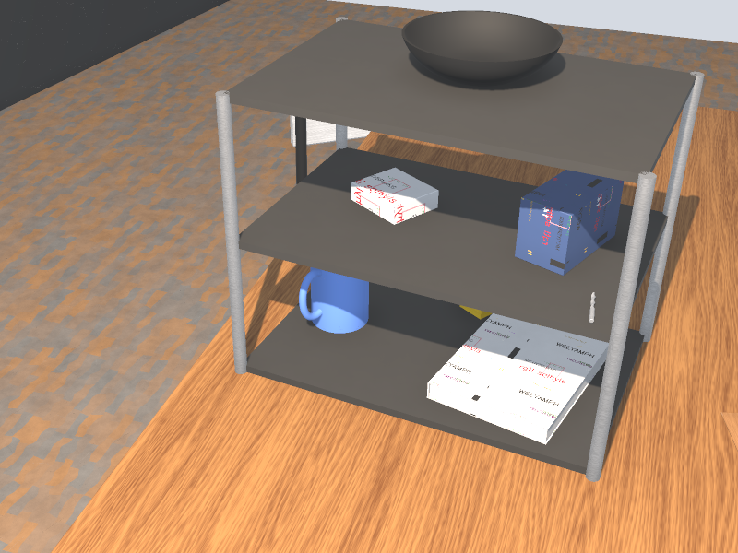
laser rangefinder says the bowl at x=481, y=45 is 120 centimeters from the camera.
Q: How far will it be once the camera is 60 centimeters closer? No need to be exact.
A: 60 centimeters
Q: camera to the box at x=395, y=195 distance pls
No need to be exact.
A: about 124 centimeters
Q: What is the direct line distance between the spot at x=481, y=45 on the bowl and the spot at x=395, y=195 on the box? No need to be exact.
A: about 21 centimeters
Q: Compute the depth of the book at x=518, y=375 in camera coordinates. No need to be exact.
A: about 123 centimeters
